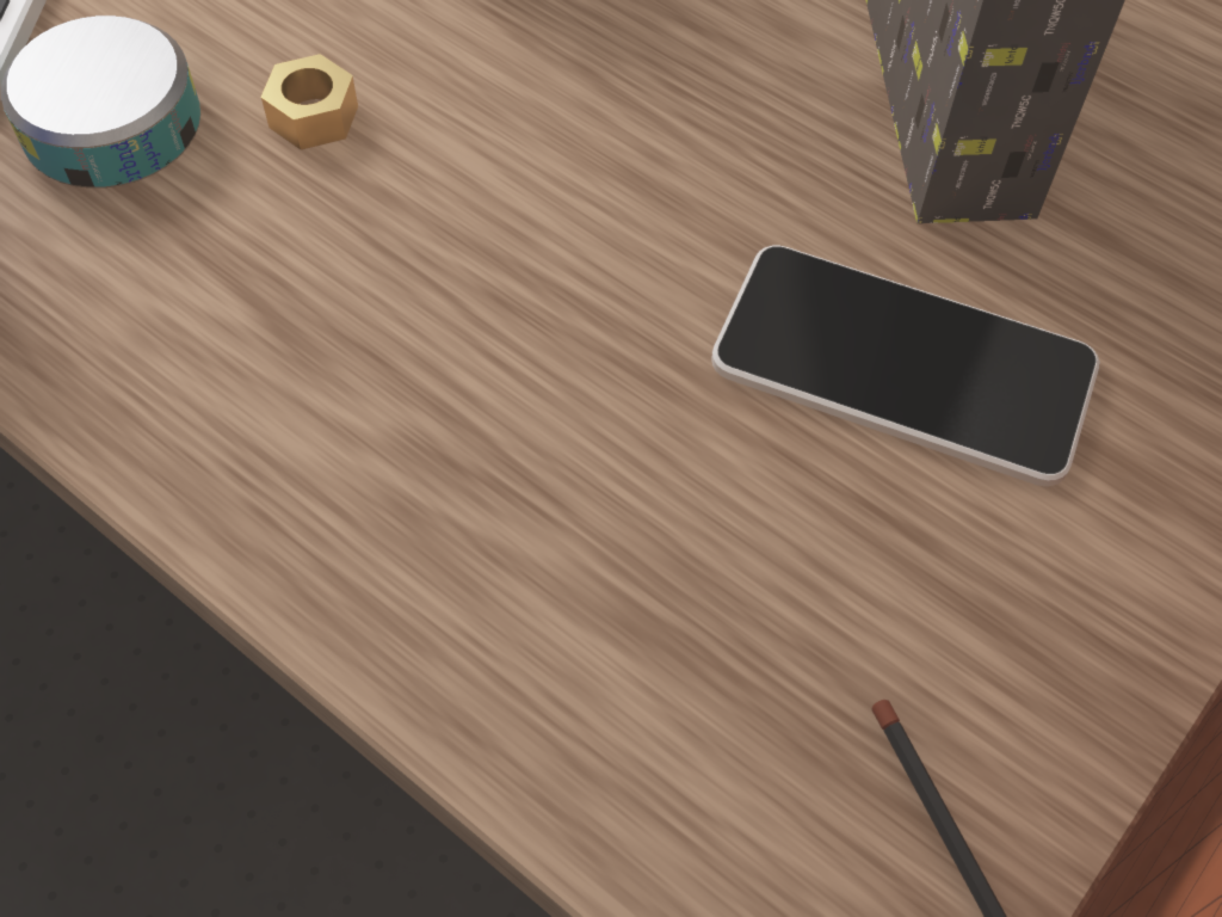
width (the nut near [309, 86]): 4 centimetres
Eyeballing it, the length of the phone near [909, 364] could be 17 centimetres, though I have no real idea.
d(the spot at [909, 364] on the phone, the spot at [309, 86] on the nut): 32 centimetres
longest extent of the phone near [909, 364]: 16 centimetres
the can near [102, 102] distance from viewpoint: 65 centimetres
